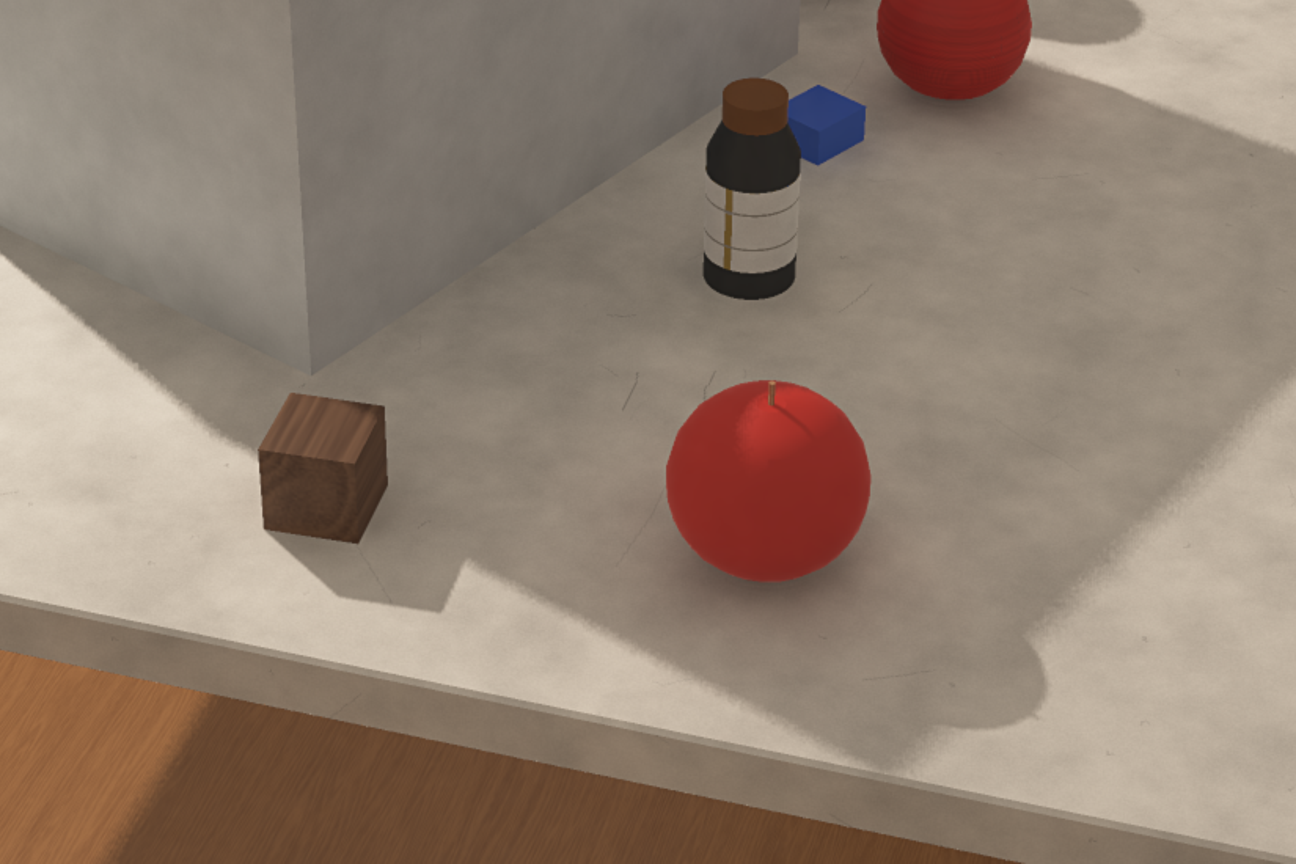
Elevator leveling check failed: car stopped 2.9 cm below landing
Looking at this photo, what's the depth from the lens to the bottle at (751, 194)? 133.7 cm
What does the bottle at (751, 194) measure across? 4.2 cm
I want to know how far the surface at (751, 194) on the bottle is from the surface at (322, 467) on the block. 25.5 cm
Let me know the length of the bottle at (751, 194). 10.4 cm
